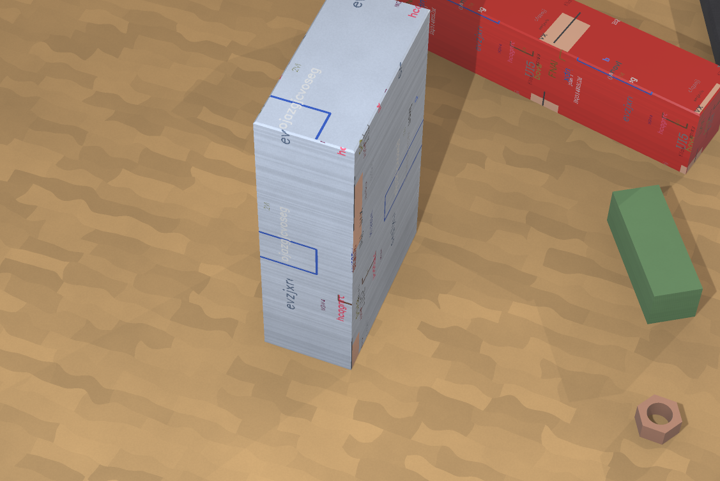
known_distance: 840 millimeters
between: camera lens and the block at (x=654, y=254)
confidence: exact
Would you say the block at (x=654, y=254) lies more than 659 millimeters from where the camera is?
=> yes
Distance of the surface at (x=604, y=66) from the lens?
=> 890 millimeters
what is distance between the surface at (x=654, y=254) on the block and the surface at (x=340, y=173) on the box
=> 207 millimeters
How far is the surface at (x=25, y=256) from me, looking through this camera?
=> 863 millimeters
